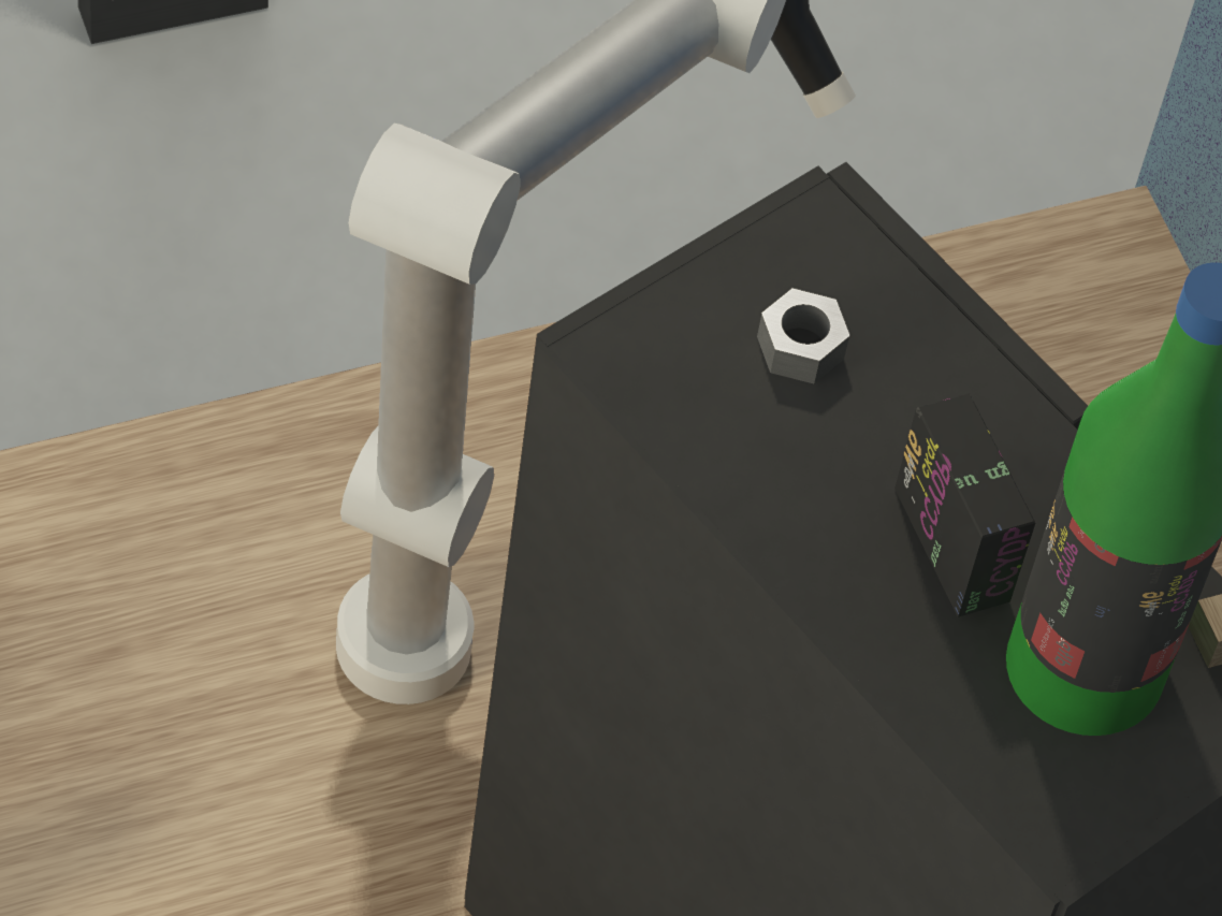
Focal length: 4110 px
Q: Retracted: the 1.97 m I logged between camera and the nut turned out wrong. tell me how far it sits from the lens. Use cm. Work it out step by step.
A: Physical size ≈ 4.4 cm
Edge pixels: (760, 325), (846, 347)
Apparent size = √((846 − 760)² + (347 − 325)²) = 89 px
Depth = focal length × physical size / apparent size = 4110 × 4.4 / 89 = 203.2 cm
